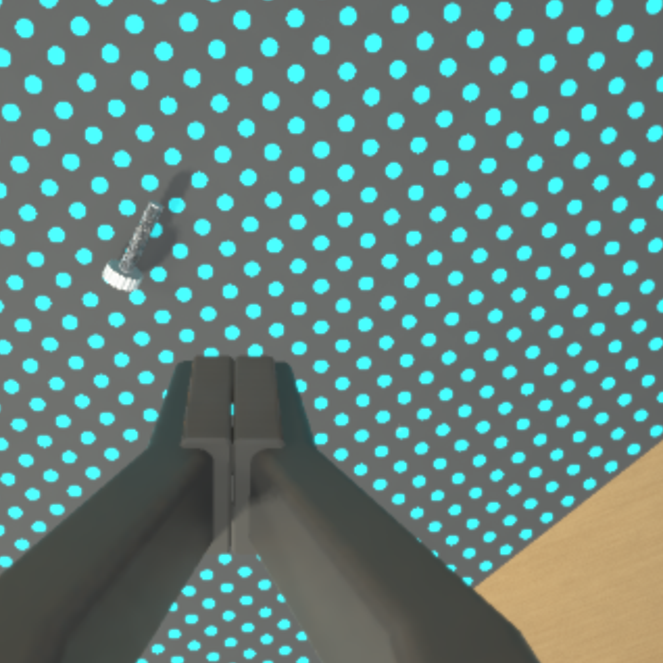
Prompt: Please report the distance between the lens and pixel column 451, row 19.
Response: Approximately 189mm.

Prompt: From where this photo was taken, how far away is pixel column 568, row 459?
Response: Approximately 297mm.

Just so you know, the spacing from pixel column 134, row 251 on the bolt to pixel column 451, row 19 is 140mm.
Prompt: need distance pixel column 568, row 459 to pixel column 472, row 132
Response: Approximately 165mm.

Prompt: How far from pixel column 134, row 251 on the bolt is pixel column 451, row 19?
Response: 140mm.

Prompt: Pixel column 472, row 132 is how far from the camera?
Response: Approximately 206mm.

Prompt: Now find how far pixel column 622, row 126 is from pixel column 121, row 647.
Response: Approximately 231mm.

